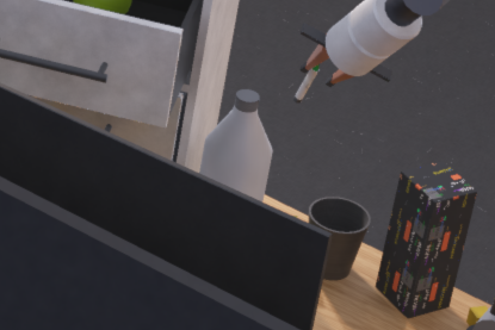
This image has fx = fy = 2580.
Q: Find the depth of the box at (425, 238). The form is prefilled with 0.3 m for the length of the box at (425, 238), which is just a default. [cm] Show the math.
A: True size ≈ 21.5 cm
Edge pixels: (408, 318), (443, 161)
Size in the image = sqrt((443 - 408)^2 + (318 - 161)^2) = 161 px
Distance from the camera = focal length * true size / size in the image = 2580 * 21.5 / 161 = 344.5 cm
